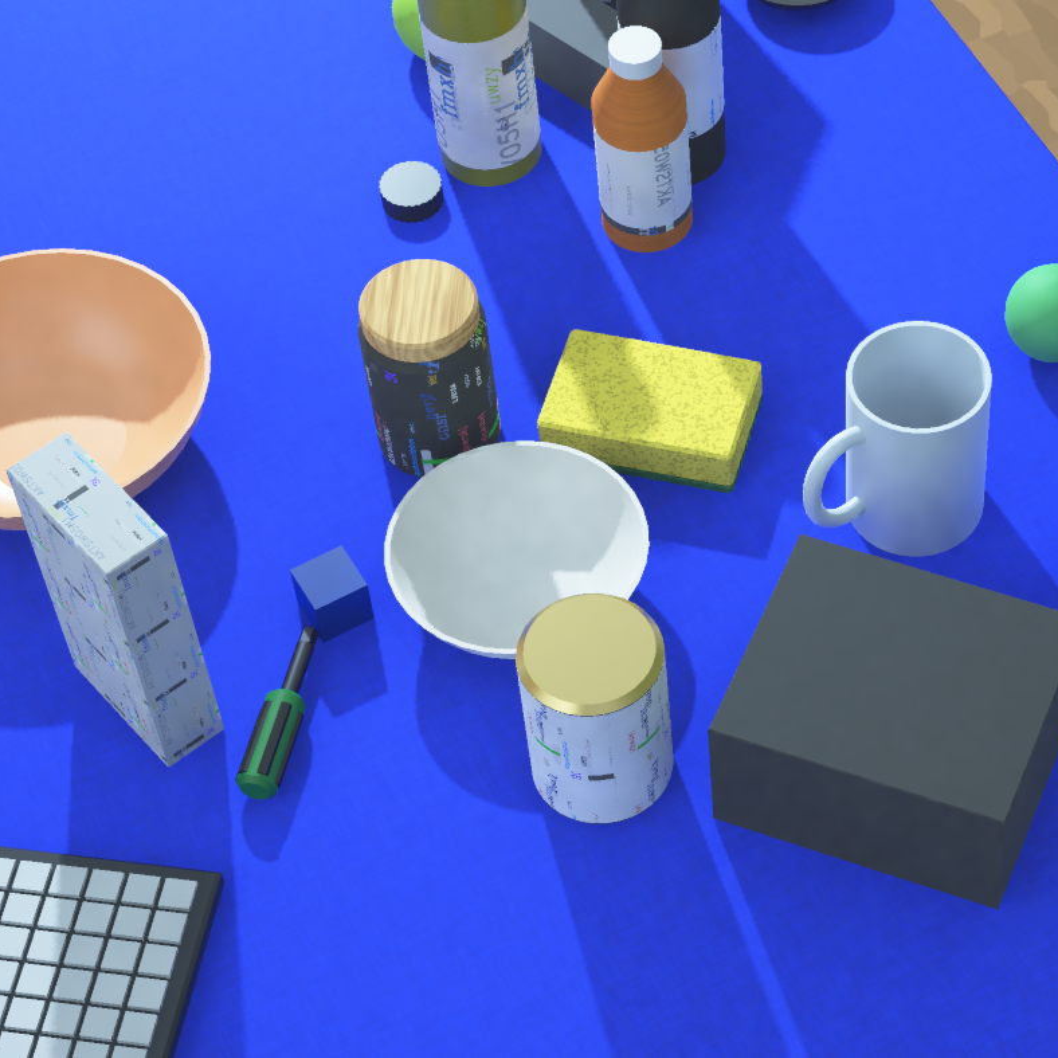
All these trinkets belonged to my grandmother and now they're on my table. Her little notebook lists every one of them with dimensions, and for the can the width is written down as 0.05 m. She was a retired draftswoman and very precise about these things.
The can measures 0.05 m across.
